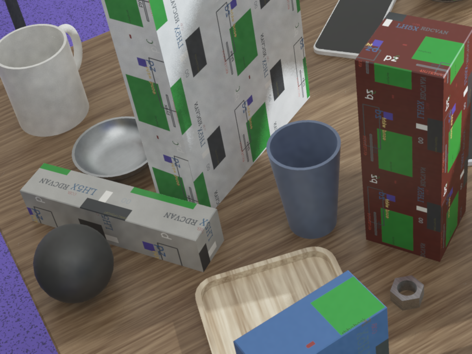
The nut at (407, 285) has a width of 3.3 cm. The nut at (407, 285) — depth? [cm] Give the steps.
True size ≈ 3.3 cm (as stated)
Edge pixels: (390, 295), (423, 290)
Size in the image = √((423 - 390)² + (295 - 290)²) = 33 px
Focal length ≈ 890 px
Distance = focal length · true size / size in the image = 890 · 3.3 / 33 = 89.0 cm
